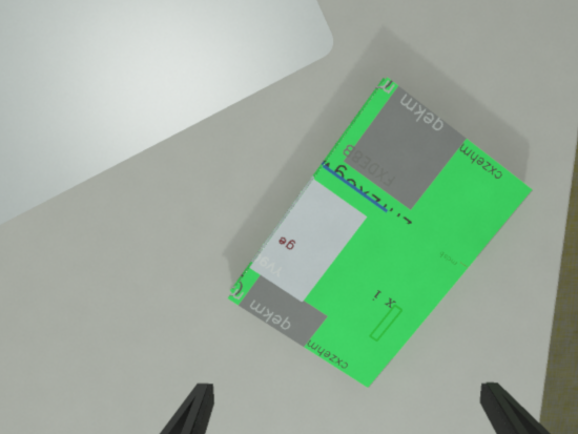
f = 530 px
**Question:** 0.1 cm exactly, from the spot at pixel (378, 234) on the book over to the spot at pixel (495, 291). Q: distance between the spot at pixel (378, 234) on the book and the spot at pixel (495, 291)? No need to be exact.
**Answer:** About 0.1 meters, going by the photo. Is 0.1 cm a typo?

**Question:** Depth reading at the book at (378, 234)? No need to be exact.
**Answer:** Roughly 0.34 meters

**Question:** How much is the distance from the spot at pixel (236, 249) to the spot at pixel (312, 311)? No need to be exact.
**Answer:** Roughly 0.06 meters

